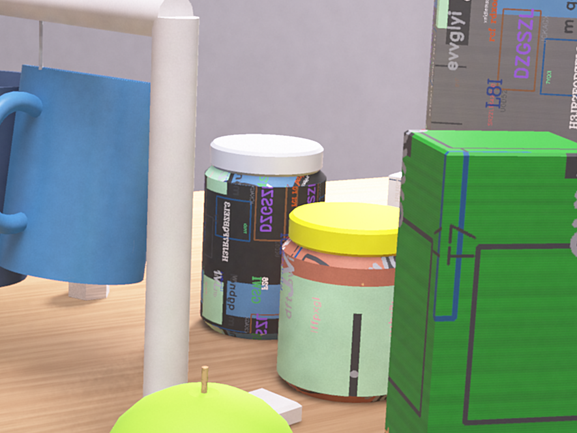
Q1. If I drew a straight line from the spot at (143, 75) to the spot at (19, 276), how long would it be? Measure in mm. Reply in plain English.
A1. It's about 3539 millimetres.

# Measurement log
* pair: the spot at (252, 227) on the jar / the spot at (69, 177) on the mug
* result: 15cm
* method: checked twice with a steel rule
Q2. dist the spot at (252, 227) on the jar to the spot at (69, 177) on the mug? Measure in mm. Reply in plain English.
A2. It's 150 millimetres.

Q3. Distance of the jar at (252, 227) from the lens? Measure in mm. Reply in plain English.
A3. The camera is 738 millimetres from the jar at (252, 227).

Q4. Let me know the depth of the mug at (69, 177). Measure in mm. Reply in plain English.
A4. The depth is 618 millimetres.

